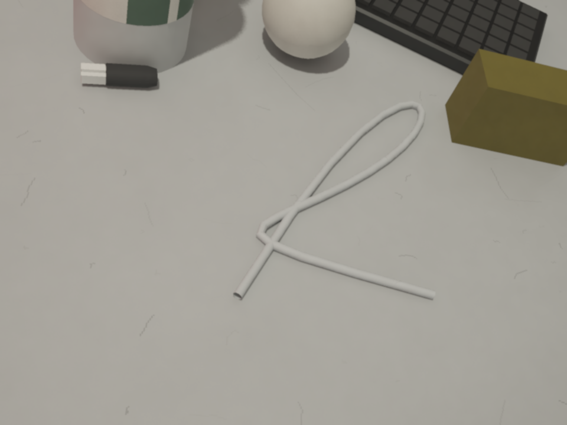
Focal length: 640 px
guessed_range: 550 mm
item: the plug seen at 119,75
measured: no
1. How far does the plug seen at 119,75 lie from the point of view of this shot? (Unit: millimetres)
404 mm
